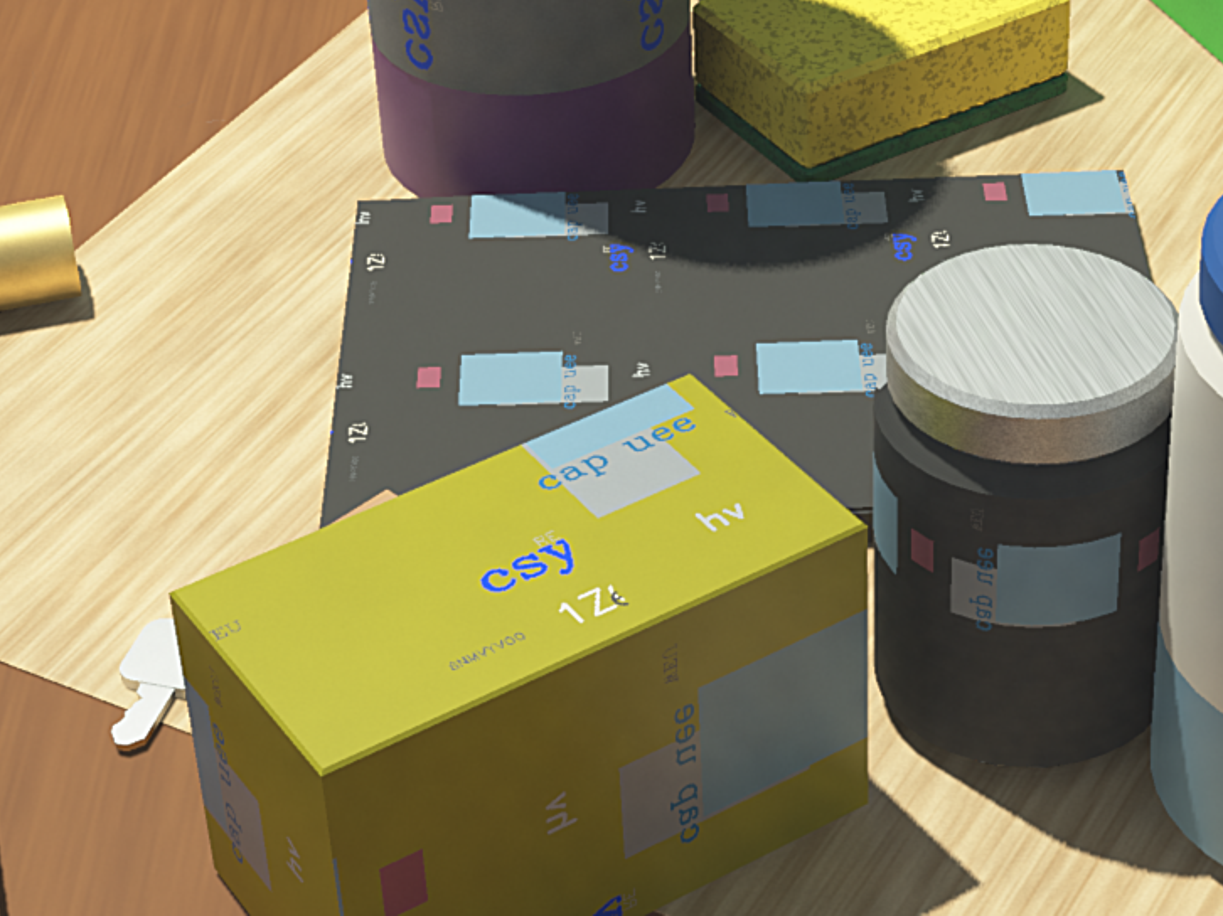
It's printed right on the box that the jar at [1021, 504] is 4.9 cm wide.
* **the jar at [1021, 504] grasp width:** 4.9 cm
